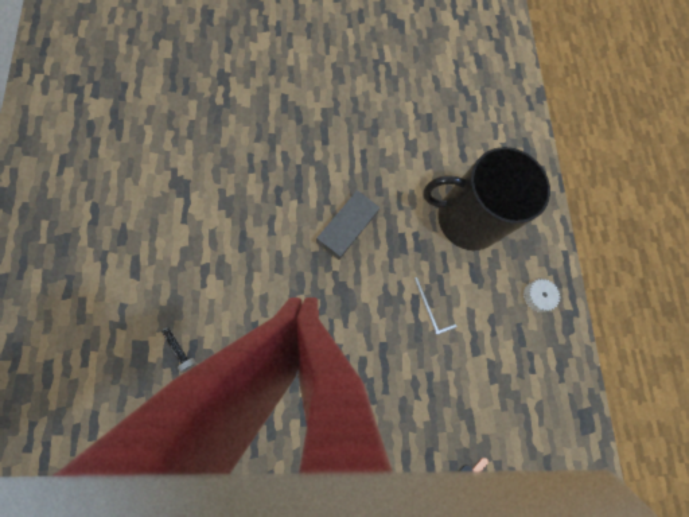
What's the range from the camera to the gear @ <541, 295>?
approx. 19.5 inches

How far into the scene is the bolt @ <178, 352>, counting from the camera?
approx. 17.1 inches

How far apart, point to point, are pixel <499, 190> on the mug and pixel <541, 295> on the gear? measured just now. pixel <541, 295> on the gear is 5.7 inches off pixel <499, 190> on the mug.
5.7 inches

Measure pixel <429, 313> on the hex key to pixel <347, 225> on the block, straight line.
approx. 5.9 inches

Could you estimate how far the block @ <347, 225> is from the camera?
approx. 19.1 inches

